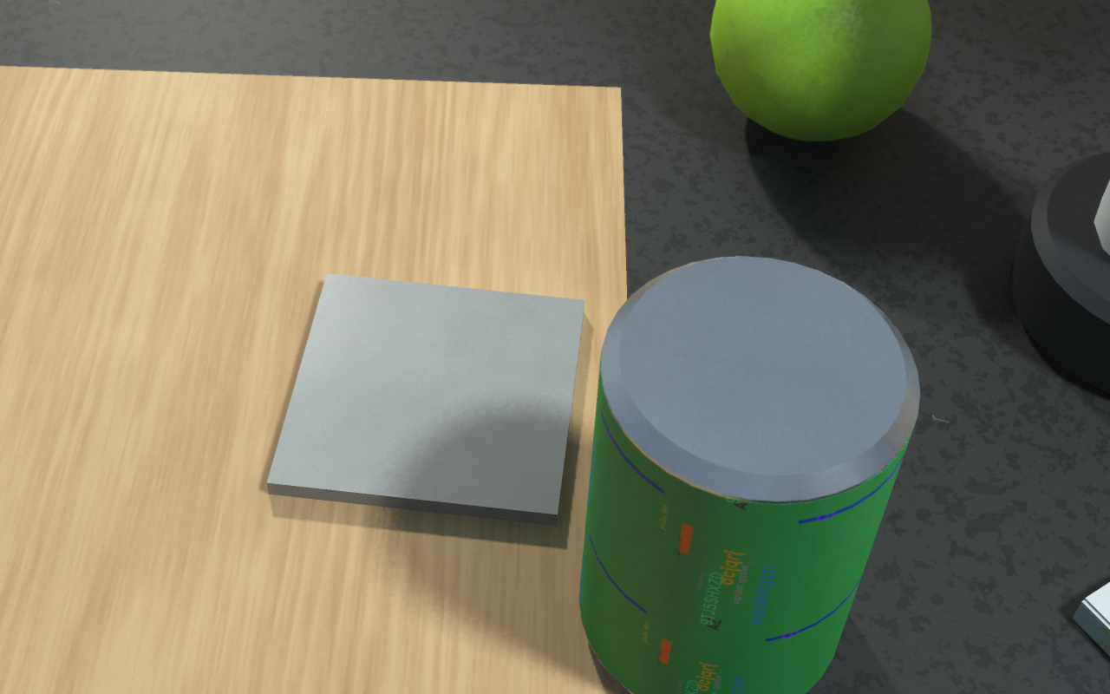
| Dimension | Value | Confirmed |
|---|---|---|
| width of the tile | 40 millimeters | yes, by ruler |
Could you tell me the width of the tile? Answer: 40 millimeters wide.
